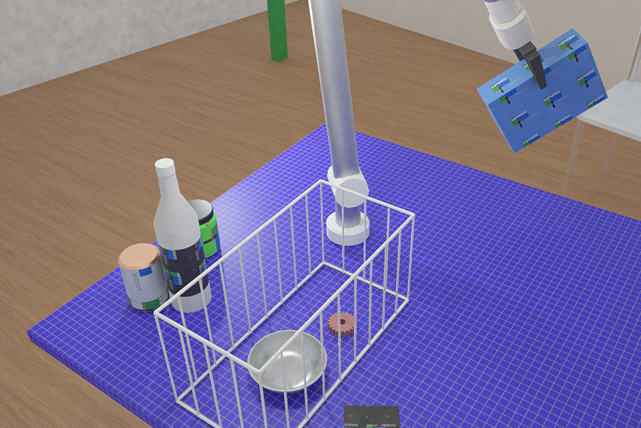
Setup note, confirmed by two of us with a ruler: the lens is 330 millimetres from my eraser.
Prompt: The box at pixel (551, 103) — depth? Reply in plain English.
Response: It's about 1255 millimetres away.

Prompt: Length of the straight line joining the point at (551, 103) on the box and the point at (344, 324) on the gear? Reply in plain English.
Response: It comes to 588 millimetres.

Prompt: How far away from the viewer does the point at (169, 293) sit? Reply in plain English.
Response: Depth: 1226 millimetres.

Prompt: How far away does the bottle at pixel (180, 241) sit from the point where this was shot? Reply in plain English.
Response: Close to 1098 millimetres.

